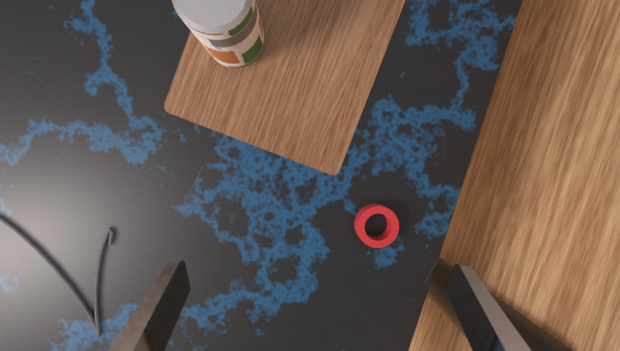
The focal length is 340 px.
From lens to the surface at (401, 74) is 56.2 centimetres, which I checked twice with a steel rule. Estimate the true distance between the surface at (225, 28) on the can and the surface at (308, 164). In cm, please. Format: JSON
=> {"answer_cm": 24.8}
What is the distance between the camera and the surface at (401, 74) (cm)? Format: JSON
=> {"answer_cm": 56.2}
